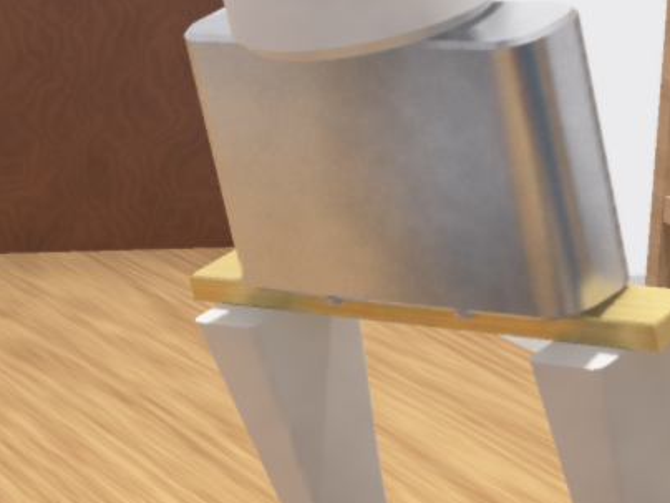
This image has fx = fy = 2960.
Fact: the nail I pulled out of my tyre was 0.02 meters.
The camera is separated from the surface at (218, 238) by 1.99 meters.
